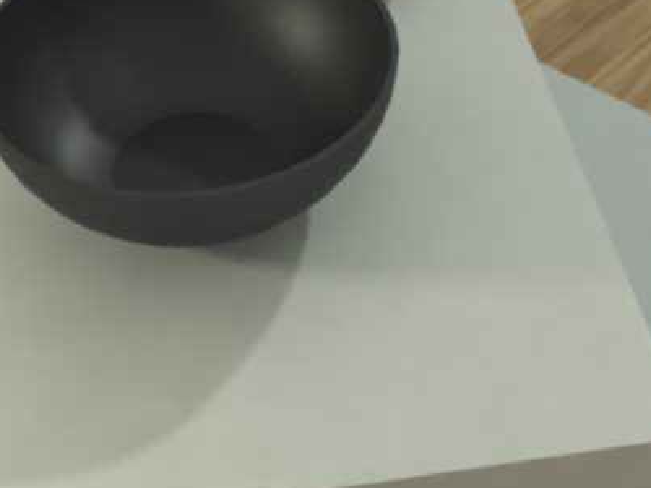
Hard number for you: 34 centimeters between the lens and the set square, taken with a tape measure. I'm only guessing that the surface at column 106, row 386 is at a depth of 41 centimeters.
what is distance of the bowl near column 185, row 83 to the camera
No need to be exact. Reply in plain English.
I'd say 84 centimeters.
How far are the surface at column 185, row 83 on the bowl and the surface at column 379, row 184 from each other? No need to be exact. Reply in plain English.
Around 10 centimeters, point to point.
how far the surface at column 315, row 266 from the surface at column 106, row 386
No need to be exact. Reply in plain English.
Roughly 10 centimeters.
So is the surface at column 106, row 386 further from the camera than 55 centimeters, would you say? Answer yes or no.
yes
